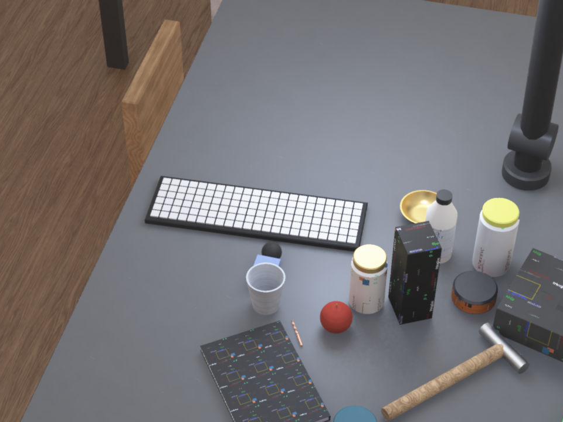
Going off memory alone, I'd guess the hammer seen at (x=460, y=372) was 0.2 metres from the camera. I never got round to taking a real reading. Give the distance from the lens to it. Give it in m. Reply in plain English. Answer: It's 2.17 metres away.
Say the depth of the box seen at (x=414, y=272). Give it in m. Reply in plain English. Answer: It's about 2.17 metres away.
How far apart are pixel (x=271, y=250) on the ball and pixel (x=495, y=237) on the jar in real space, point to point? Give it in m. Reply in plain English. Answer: My estimate is 0.43 metres.
